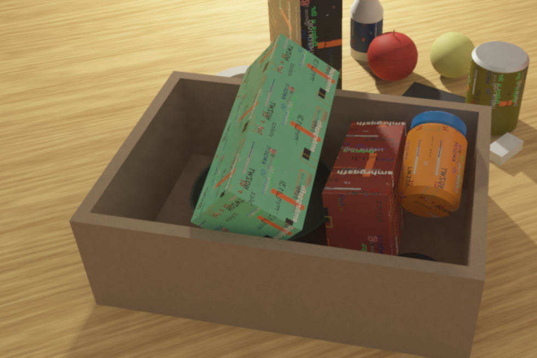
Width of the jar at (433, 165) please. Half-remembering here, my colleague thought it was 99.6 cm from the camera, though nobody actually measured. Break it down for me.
Distance ≈ 72.4 cm
Edge pixels: (403, 160), (463, 167)
Apparent size = √((463 − 403)² + (167 − 160)²) = 60 px
Focal length ≈ 710 px
Real size = distance × apparent size ÷ focal length = 72.4 × 60 ÷ 710 = 6.1 cm
